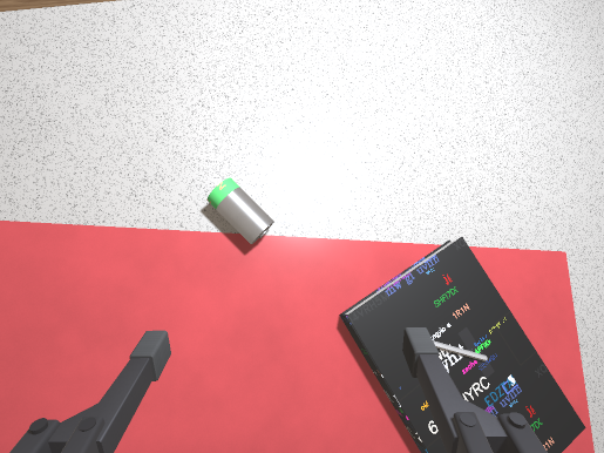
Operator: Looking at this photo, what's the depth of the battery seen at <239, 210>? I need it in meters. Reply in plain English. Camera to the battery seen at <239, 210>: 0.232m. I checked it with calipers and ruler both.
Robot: The camera is separated from the battery seen at <239, 210> by 0.232m.
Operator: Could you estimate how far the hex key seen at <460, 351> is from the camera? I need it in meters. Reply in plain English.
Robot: Relative to the camera, the hex key seen at <460, 351> sits at a depth of 0.243m.
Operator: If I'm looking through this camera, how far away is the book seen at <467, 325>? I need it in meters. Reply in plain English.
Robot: Along the camera's viewing axis, the book seen at <467, 325> is 0.251m out.
